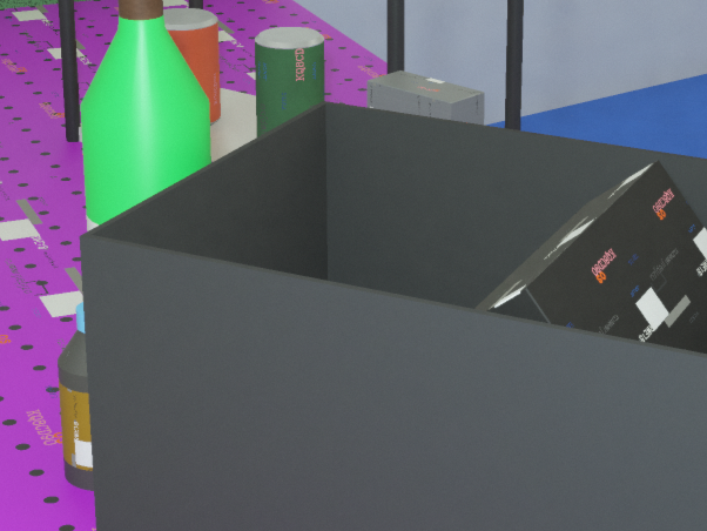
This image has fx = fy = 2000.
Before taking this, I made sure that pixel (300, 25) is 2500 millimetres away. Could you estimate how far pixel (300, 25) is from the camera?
2500 millimetres
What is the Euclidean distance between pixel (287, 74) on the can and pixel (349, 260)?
approx. 477 millimetres
